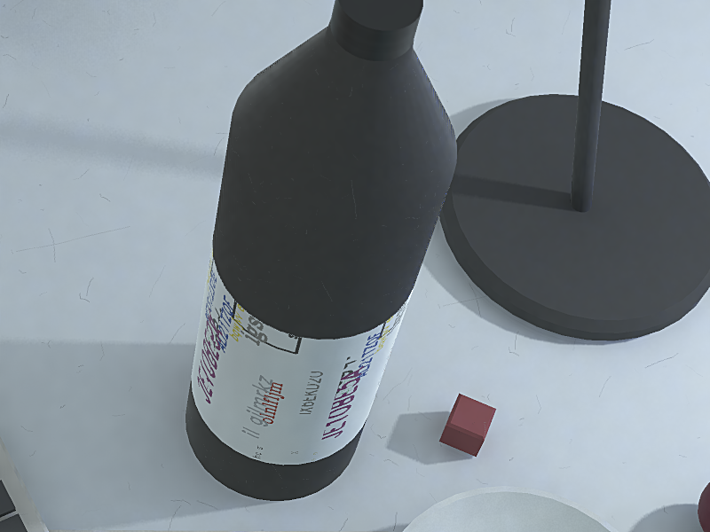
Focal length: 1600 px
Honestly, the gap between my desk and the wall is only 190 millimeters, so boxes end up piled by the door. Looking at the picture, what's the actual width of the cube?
20 millimeters.
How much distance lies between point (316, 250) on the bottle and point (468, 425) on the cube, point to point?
226 millimeters.
